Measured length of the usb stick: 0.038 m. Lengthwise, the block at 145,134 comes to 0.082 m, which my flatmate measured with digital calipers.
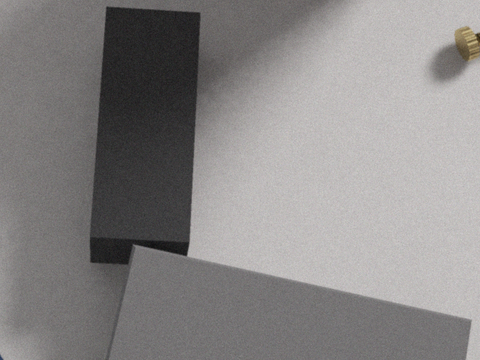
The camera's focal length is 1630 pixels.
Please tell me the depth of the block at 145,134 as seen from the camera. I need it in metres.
The depth is 0.536 m.
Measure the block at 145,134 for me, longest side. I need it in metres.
It's 0.082 m long.
